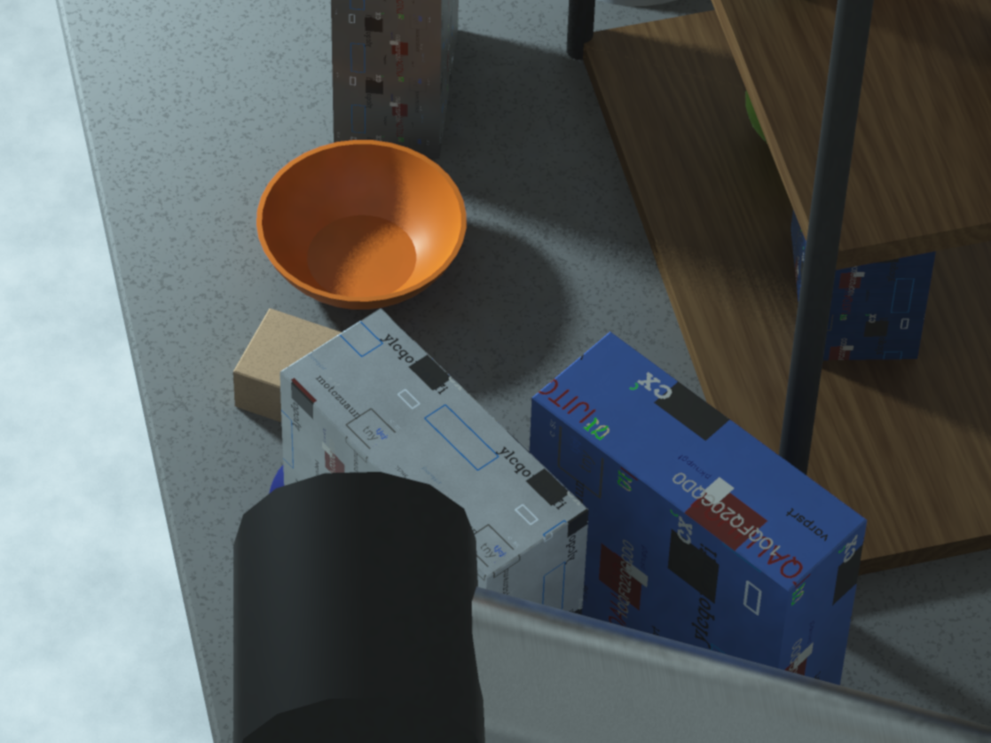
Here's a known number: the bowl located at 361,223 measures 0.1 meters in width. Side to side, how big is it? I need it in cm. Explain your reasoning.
Physical size = 10.0 cm (from the question)
There's nothing to calculate: the width is 10.0 cm.
